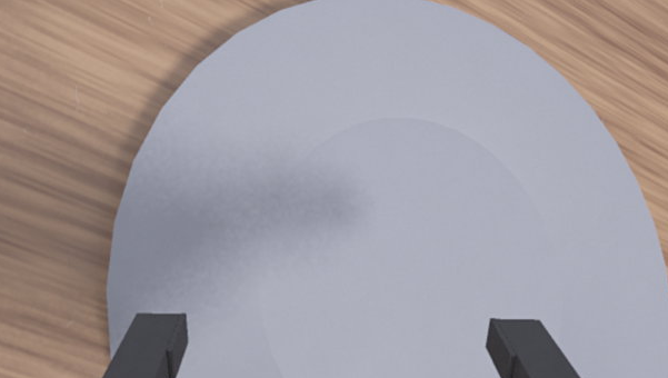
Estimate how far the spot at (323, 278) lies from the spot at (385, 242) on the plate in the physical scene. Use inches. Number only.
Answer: 1.3
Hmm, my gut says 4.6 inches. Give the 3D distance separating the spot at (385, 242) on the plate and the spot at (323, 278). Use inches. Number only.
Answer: 1.3
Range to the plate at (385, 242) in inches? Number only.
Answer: 9.3
